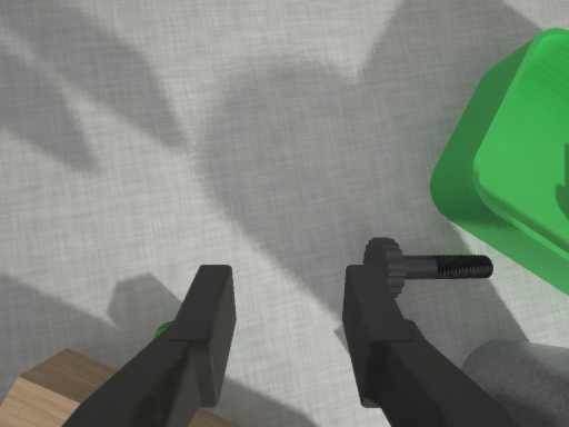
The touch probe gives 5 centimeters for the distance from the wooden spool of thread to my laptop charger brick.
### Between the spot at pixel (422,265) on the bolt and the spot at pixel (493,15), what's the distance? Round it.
Roughly 16 centimeters in a straight line.

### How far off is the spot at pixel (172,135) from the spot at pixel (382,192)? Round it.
11 centimeters or so.

